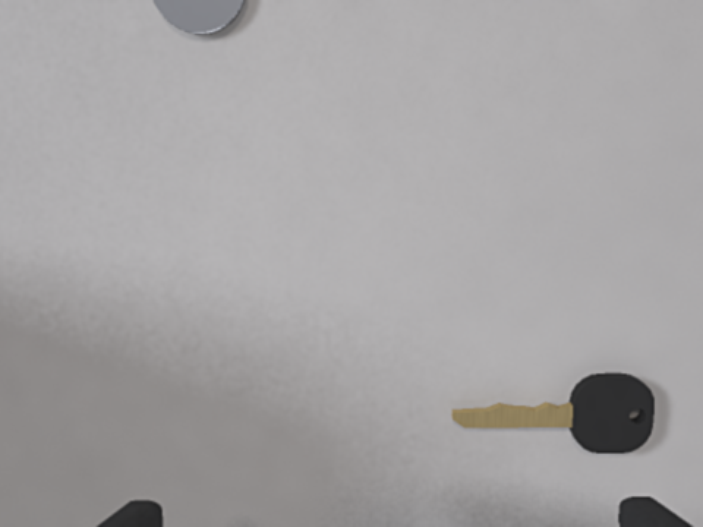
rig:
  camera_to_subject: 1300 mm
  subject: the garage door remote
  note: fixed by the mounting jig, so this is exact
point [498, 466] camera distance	145 mm.
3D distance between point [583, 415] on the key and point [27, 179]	145 mm.
